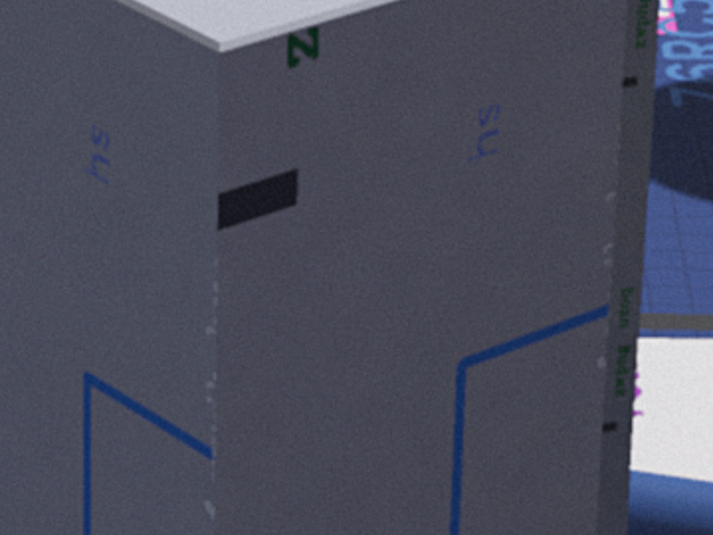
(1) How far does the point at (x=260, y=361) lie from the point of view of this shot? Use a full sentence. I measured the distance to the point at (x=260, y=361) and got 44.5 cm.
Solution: The point at (x=260, y=361) is at a depth of 44.5 cm.
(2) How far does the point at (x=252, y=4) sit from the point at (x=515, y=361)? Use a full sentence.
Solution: Taking depth into account, the point at (x=515, y=361) and the point at (x=252, y=4) are 6.3 cm apart.
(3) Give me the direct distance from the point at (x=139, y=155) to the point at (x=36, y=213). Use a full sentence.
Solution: A straight line from the point at (x=139, y=155) to the point at (x=36, y=213) would be 2.4 cm long.
